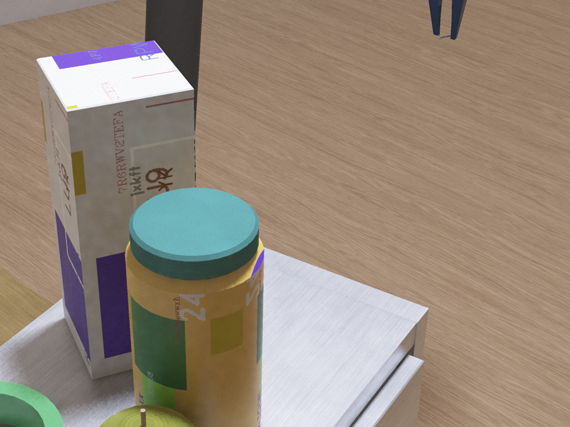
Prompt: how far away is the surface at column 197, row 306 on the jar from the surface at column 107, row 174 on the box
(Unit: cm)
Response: About 9.8 centimetres.

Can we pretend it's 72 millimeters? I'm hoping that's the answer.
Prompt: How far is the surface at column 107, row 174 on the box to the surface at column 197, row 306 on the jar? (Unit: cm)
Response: About 9.8 centimetres.

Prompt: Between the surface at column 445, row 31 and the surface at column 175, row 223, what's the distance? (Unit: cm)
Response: About 426.9 centimetres.

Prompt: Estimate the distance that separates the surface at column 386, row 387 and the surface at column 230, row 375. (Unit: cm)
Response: About 15.2 centimetres.

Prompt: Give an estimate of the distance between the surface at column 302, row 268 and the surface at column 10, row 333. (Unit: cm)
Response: About 82.8 centimetres.

